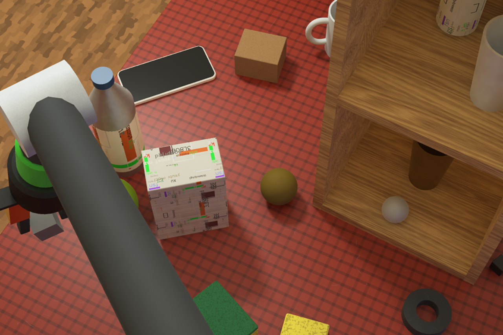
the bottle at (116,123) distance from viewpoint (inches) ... 44
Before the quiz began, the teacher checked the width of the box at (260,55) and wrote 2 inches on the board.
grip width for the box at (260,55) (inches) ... 2
